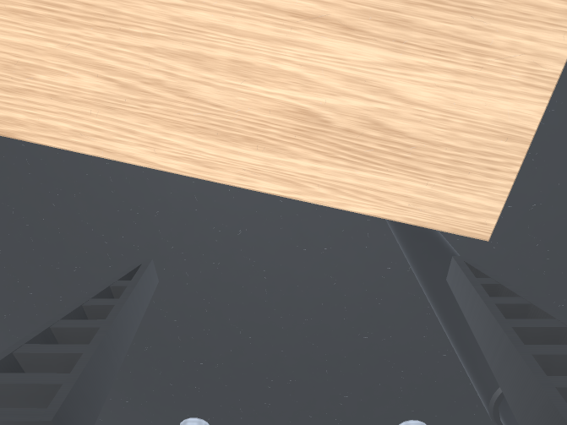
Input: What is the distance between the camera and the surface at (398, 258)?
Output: 1124 mm
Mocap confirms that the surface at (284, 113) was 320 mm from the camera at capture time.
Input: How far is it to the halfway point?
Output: 160 mm
